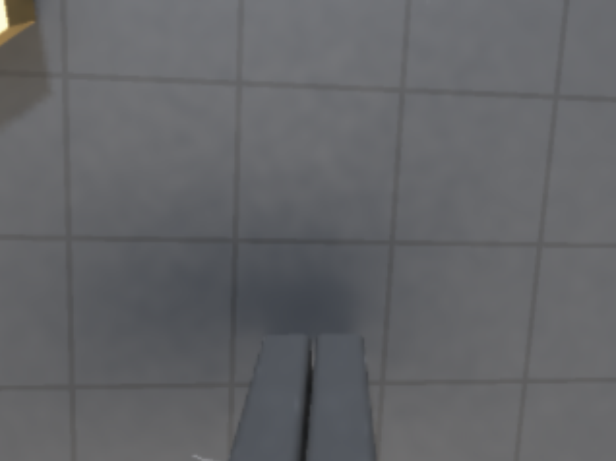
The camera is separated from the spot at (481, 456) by 15 centimetres.
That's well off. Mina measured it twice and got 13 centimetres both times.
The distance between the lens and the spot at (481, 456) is 13 centimetres.
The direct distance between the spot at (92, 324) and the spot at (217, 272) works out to 2 centimetres.
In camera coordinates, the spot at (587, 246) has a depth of 12 centimetres.
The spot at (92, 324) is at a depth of 12 centimetres.
